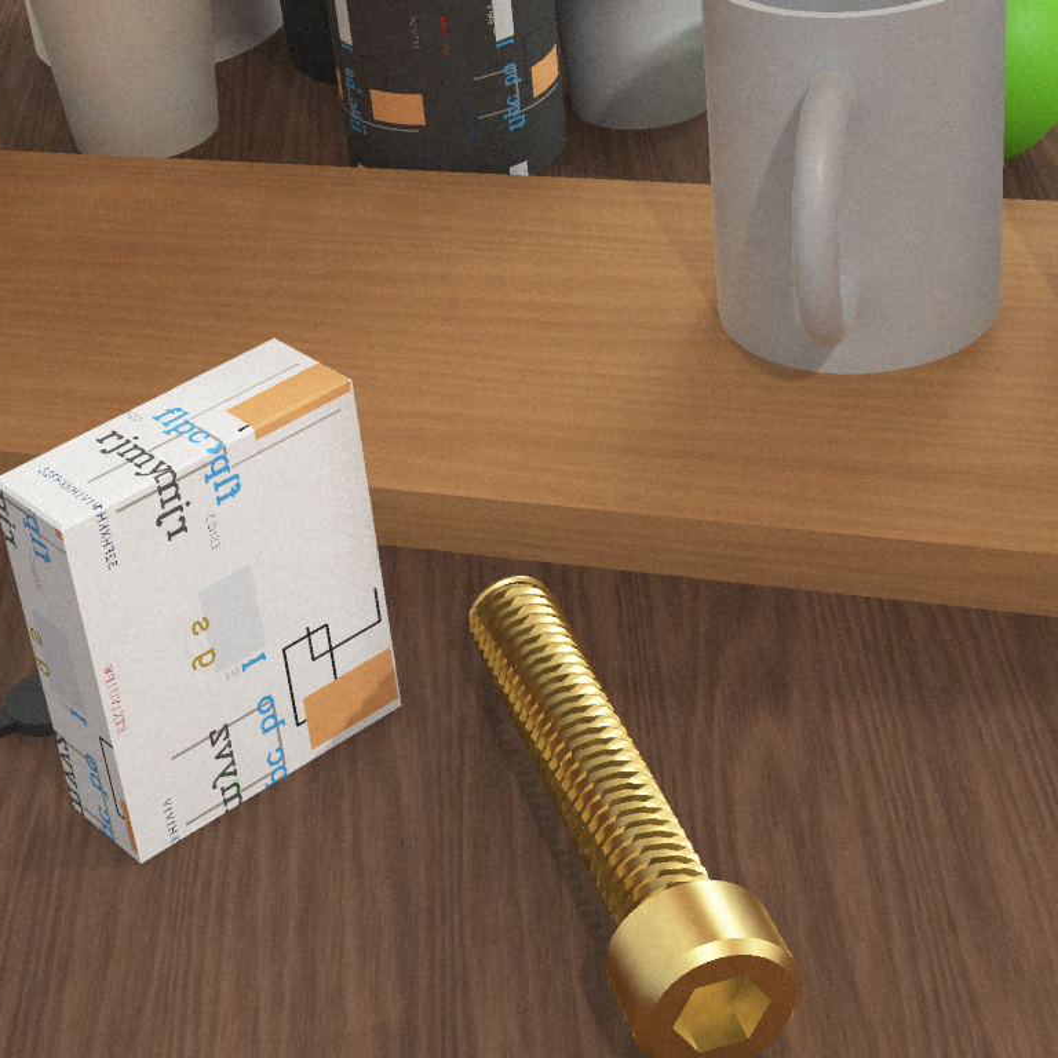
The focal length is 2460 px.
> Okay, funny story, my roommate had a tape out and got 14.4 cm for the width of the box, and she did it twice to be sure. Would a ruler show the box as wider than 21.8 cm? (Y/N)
N
